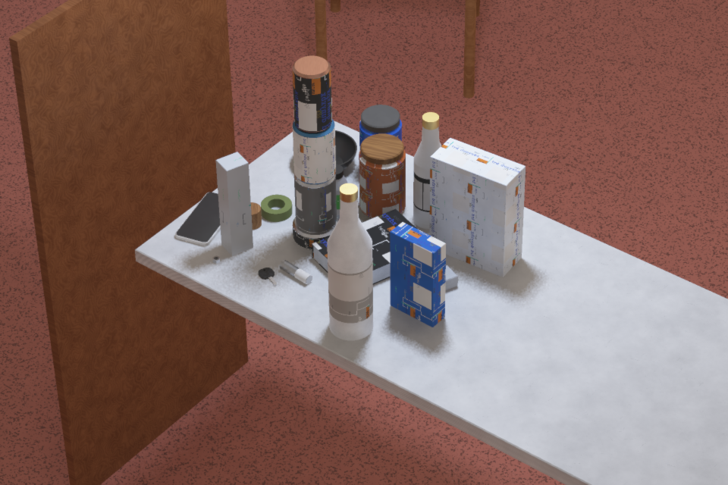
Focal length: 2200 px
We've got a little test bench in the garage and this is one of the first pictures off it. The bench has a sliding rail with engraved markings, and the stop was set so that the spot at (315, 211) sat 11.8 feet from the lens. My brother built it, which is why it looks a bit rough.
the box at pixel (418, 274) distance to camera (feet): 11.3
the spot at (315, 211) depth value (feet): 11.8
